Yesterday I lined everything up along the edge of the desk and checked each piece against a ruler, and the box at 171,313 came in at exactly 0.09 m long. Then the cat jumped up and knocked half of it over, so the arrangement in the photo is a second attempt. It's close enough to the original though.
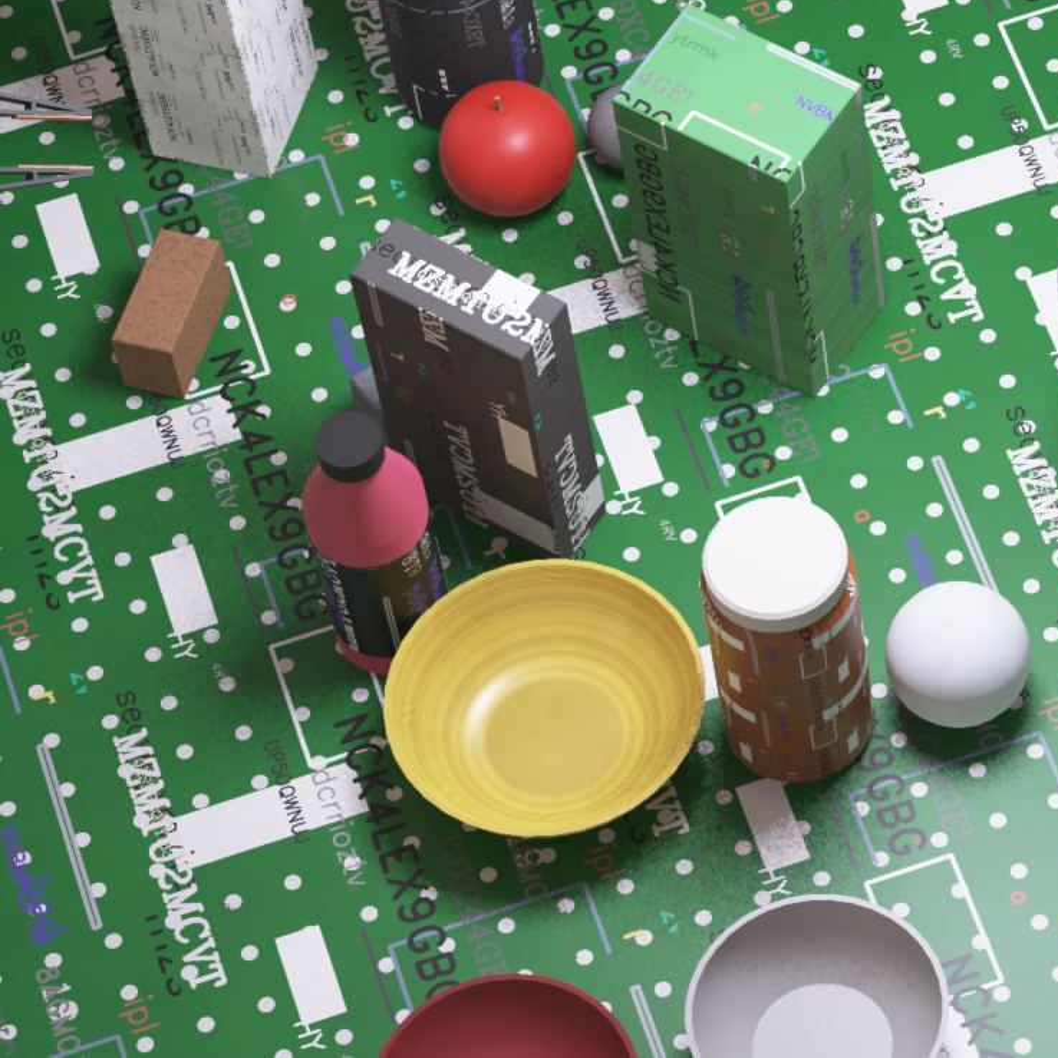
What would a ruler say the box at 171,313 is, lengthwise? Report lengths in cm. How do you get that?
Actual span = 9.0 cm, as given
Answer: 9.0 cm
